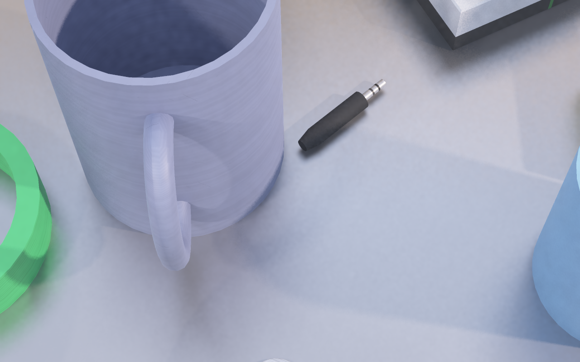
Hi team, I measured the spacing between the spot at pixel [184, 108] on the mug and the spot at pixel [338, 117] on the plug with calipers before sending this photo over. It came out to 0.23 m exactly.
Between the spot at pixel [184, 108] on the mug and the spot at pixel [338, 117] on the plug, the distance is 0.23 m.
